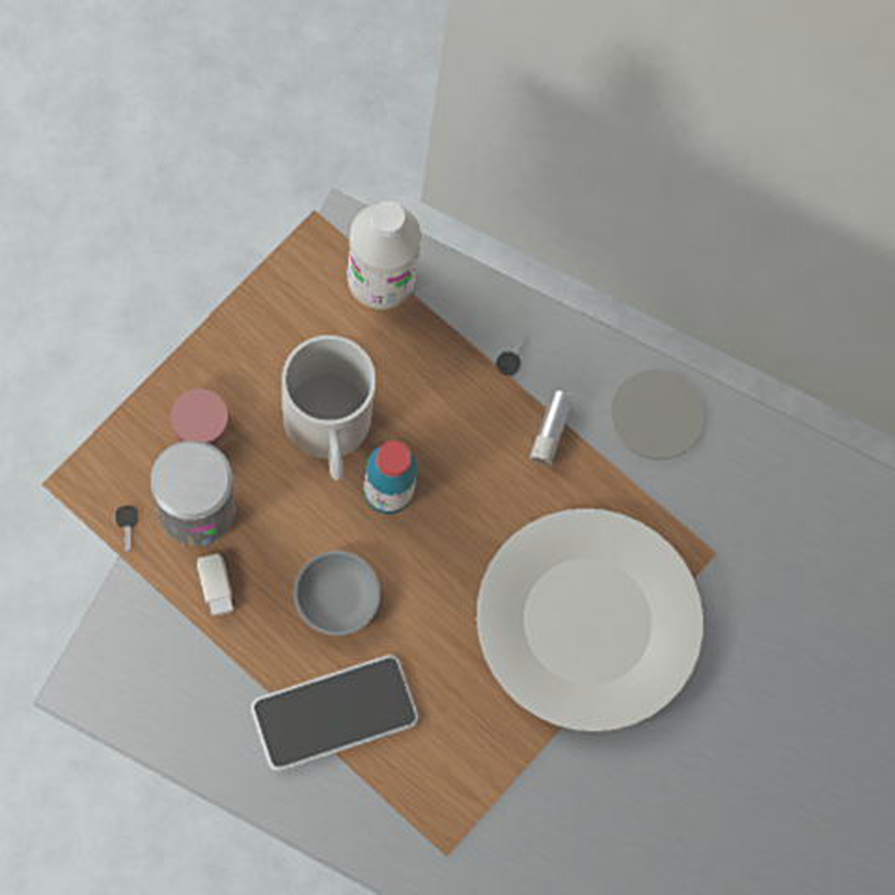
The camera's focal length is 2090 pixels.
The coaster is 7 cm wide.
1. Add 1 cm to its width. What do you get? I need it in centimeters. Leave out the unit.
8
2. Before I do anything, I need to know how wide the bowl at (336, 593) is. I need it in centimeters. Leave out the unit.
6
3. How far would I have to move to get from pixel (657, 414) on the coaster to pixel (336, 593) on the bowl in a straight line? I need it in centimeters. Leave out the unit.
28
